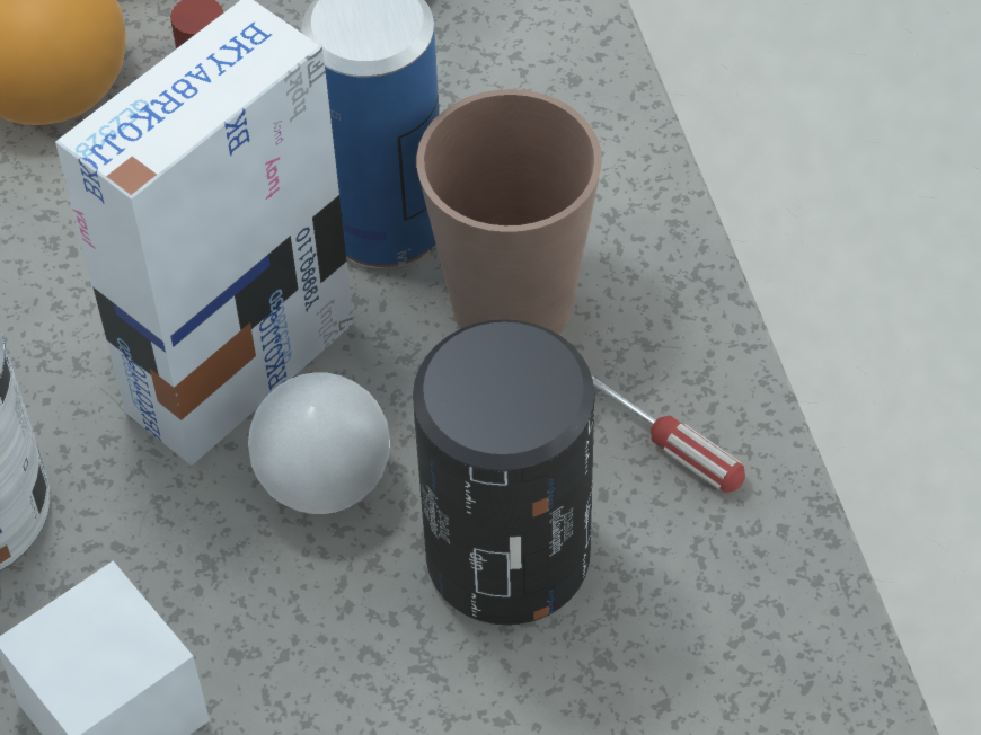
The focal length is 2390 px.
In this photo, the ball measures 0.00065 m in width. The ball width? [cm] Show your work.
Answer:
0.00065 m can't be right, so I'll go by the picture.
Depth ≈ 94.6 cm
Edges: (253, 421), (385, 465)
Size in the image = √((385 - 253)² + (465 - 421)²) = 139 px
Actual size = depth × size in the image / focal length = 94.6 × 139 / 2390 = 5.5 cm
